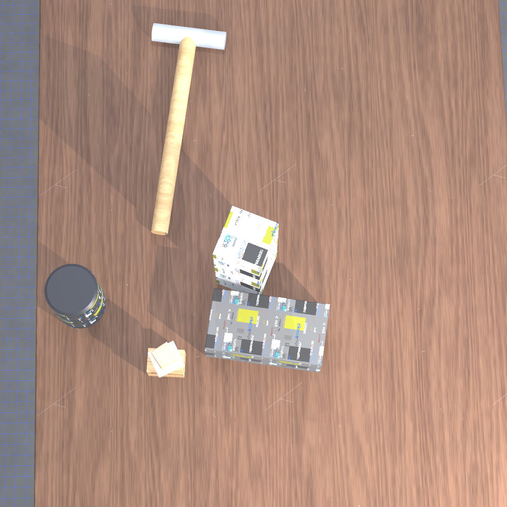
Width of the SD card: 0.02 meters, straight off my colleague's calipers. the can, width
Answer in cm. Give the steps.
Depth ≈ 189.5 cm
Edges: (54, 311), (96, 280)
Apparent size = √((96 - 54)² + (311 - 280)²) = 52 px
Focal length ≈ 1380 px
Physical size = depth · apparent size / focal length = 189.5 · 52 / 1380 = 7.1 cm
